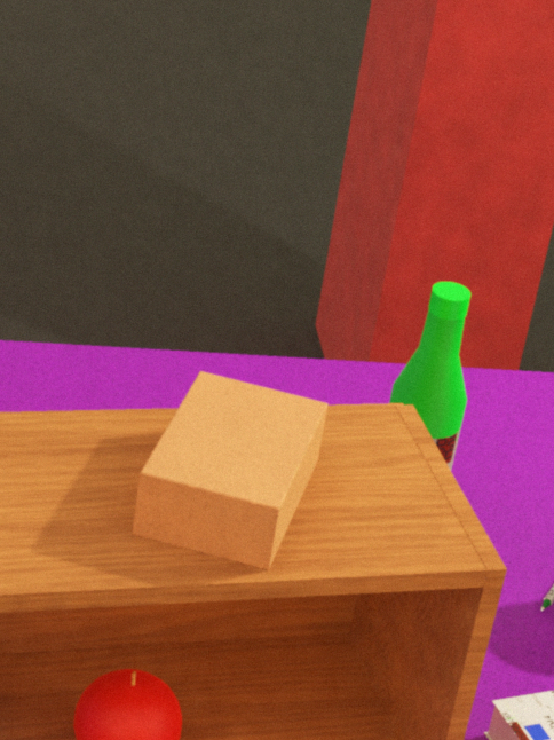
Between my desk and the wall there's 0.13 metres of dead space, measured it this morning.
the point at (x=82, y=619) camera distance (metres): 1.42
